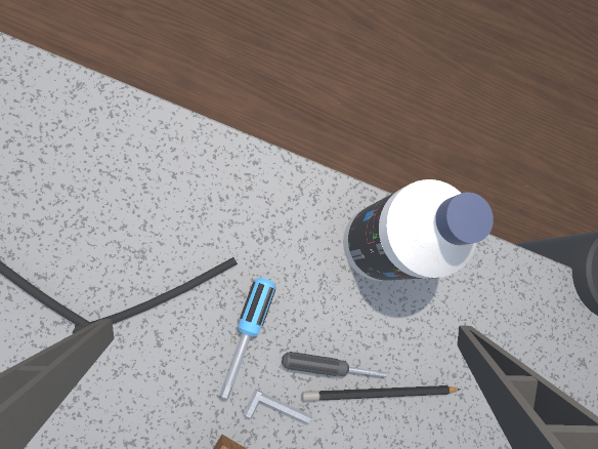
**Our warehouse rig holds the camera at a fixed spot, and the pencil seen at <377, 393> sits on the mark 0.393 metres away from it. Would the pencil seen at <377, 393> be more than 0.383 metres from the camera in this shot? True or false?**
true

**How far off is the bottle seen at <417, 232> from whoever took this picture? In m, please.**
around 0.294 metres

